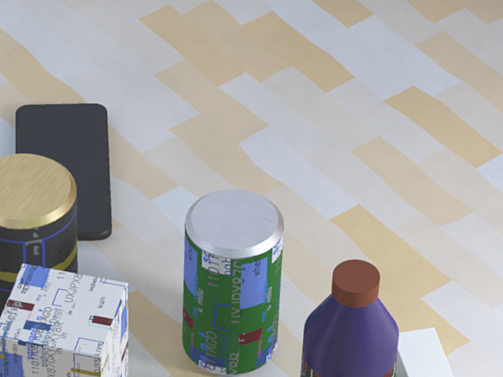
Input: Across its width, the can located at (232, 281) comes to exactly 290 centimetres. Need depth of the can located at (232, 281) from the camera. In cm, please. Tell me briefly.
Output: 182 centimetres, roughly.
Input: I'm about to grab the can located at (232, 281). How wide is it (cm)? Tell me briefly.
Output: That 290 centimetres doesn't fit this picture. I'd estimate 7 centimetres.
